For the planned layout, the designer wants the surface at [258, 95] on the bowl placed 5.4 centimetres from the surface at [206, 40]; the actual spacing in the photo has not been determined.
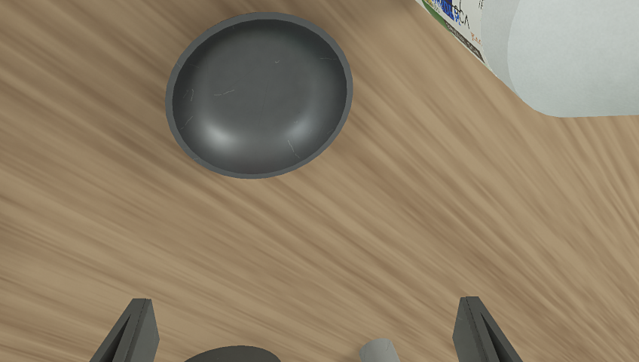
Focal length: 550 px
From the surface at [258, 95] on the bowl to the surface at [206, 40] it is 4.3 centimetres.
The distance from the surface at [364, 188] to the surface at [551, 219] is 15.6 centimetres.
